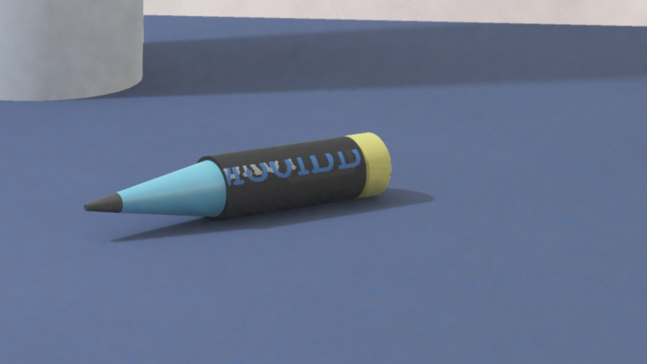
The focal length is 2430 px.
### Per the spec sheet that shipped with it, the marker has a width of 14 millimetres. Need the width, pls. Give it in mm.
14 millimetres

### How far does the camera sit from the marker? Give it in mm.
521 millimetres

